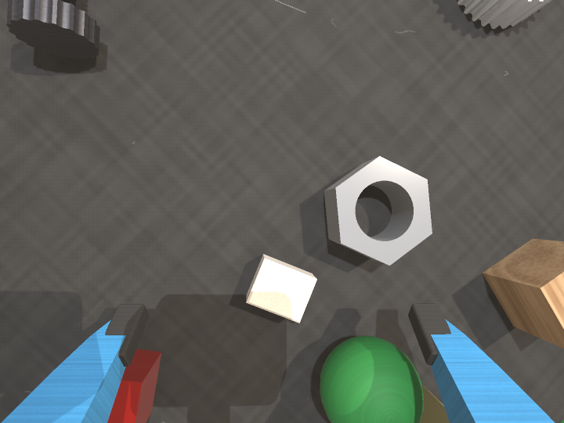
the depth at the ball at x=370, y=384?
112 mm.
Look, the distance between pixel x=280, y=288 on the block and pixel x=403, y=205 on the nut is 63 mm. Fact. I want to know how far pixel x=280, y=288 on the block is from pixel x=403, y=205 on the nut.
63 mm.
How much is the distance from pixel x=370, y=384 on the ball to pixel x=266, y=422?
61 mm.
